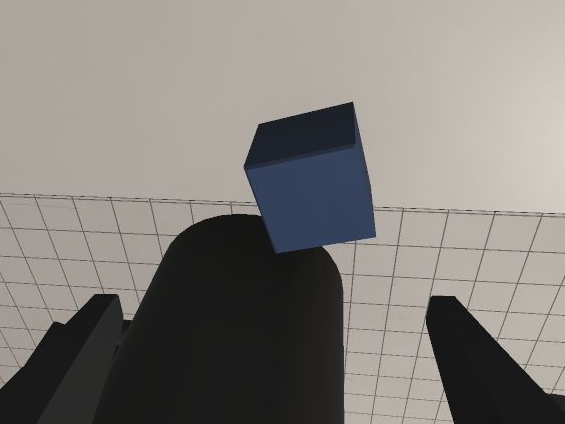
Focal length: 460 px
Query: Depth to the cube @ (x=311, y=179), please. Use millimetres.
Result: about 131 mm
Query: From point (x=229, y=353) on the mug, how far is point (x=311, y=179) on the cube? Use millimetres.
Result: about 53 mm
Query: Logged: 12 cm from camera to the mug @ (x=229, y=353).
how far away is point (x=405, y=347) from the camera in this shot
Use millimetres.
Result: about 204 mm
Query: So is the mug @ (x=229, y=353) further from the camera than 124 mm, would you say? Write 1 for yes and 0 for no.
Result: 0
